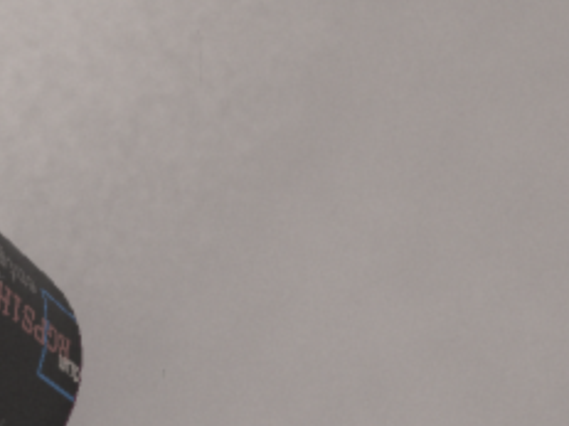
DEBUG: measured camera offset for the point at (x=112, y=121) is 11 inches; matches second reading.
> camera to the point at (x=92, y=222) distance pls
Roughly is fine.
10 inches from the camera.
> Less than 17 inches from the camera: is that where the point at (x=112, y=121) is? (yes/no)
yes
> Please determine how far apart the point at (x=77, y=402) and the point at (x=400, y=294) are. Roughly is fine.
3 inches
